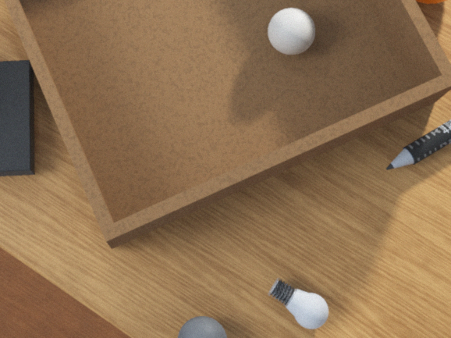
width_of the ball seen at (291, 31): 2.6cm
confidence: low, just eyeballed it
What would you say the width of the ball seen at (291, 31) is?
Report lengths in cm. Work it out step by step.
Distance ≈ 80.9 cm
Edges: (268, 31), (314, 31)
Apparent size = 314 − 268 = 46 px
Focal length ≈ 970 px
Physical size = distance × apparent size ÷ focal length = 80.9 × 46 ÷ 970 = 3.8 cm
